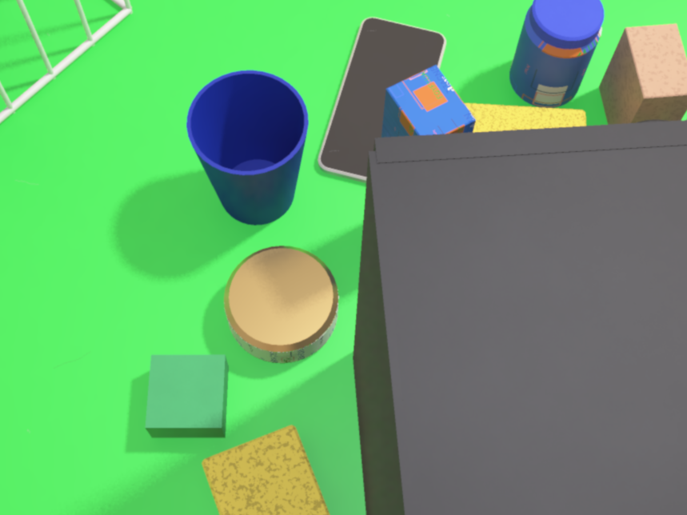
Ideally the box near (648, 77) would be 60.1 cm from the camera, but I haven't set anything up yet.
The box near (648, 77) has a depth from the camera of 77 cm.
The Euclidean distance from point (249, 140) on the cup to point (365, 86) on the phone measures 11.7 cm.
